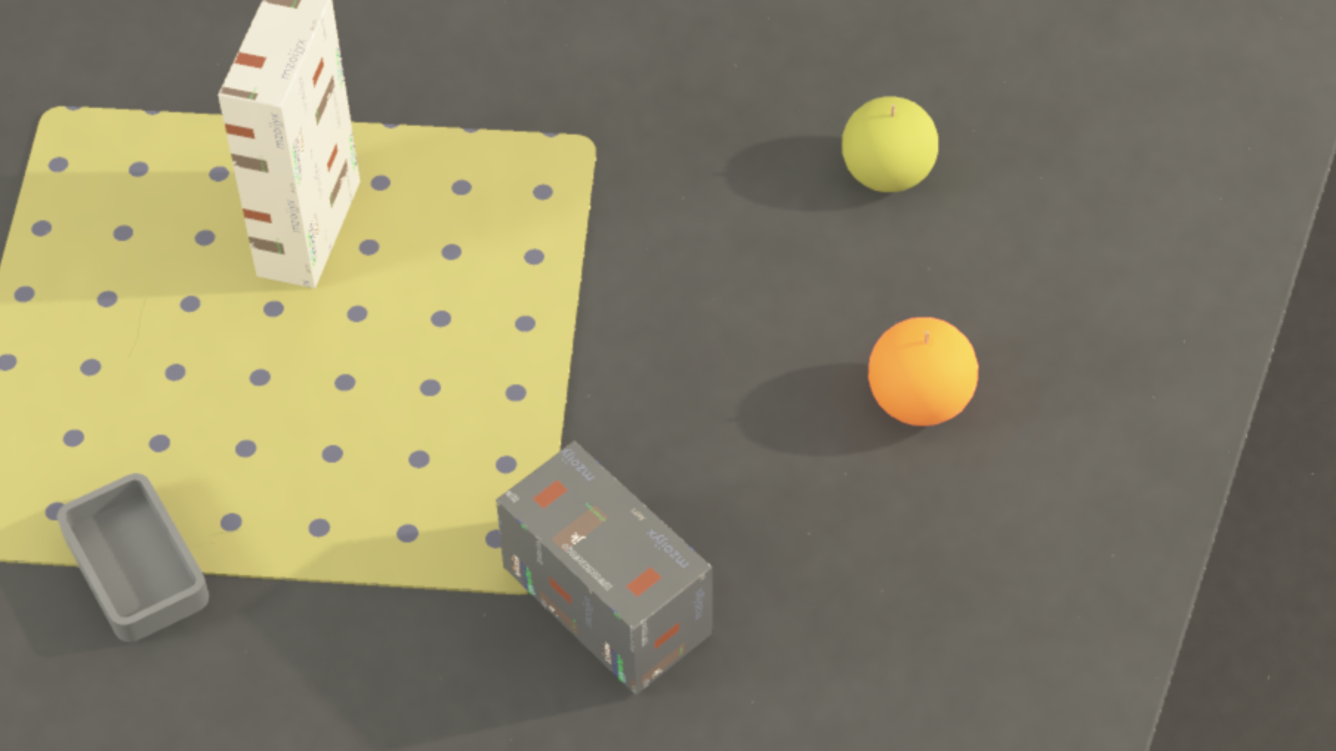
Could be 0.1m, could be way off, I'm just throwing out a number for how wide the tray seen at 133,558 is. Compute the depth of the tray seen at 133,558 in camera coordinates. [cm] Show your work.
True span ≈ 6.0 cm
Edge pixels: (88, 581), (178, 532)
Span in the image = √((178 - 88)² + (581 - 532)²) = 102 px
Focal length ≈ 2830 px
Depth = focal length × true span / span in the image = 2830 × 6.0 / 102 = 166.5 cm
